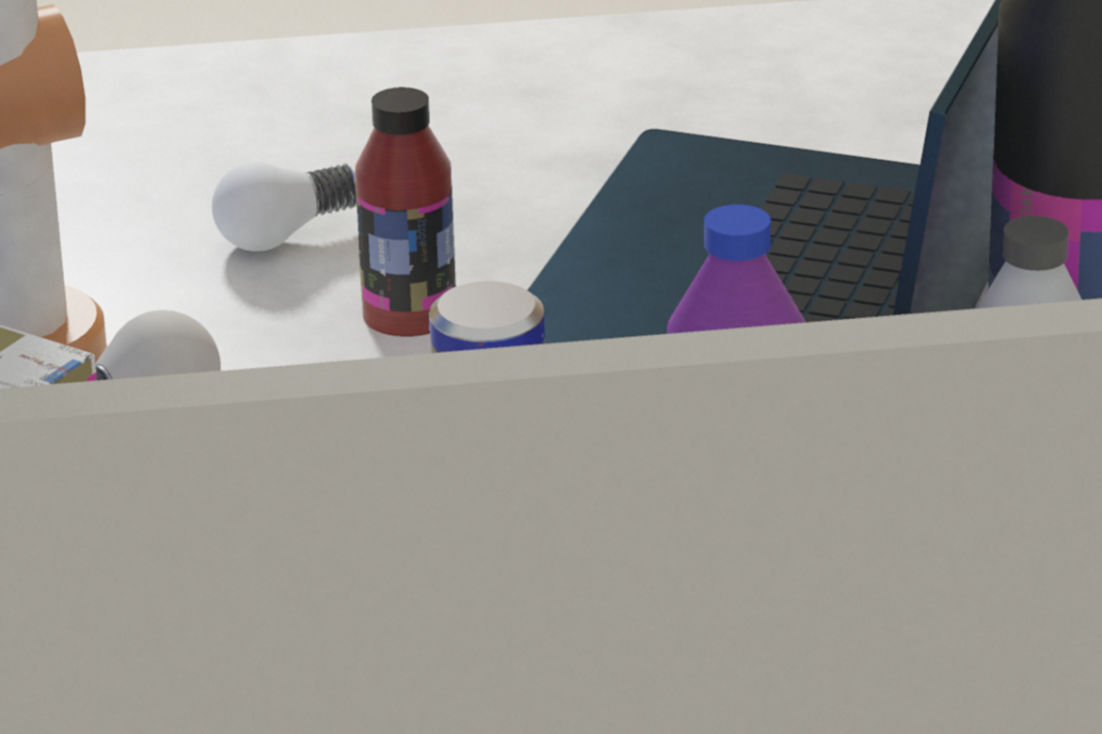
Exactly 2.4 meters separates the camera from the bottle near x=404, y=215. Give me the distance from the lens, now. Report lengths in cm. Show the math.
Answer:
Depth ≈ 240.0 cm (your figure)
Answer: 240.0 cm
